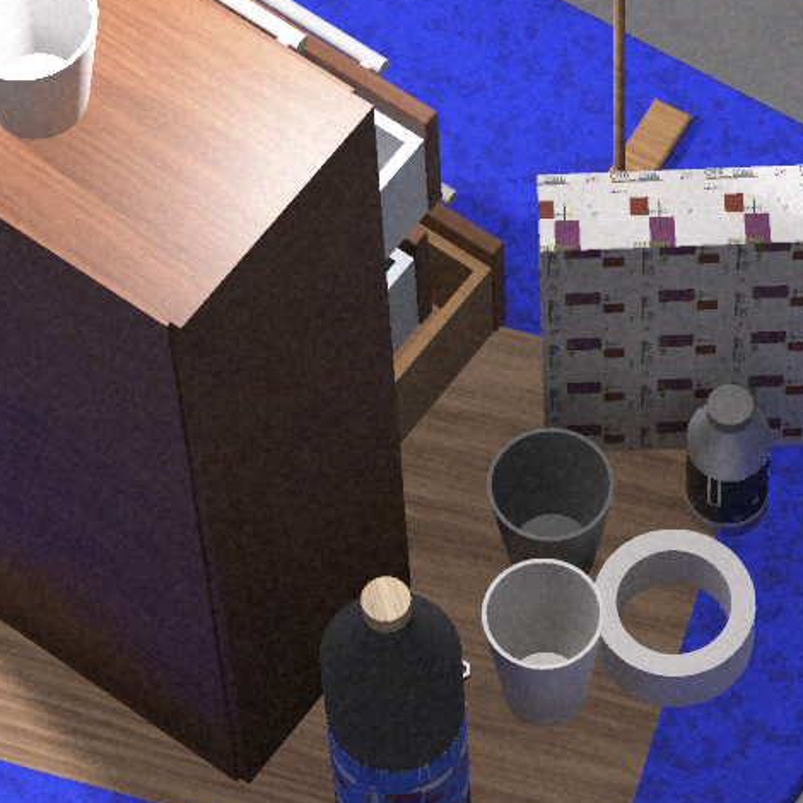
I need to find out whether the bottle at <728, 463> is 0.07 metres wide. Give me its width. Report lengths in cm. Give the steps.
Distance ≈ 338.9 cm
Endpoints: (688, 459), (768, 462)
Span in pixels = √((768 - 688)² + (462 - 459)²) = 80 px
Focal length ≈ 5150 px
Actual span = distance · span in pixels / focal length = 338.9 · 80 / 5150 = 5.3 cm
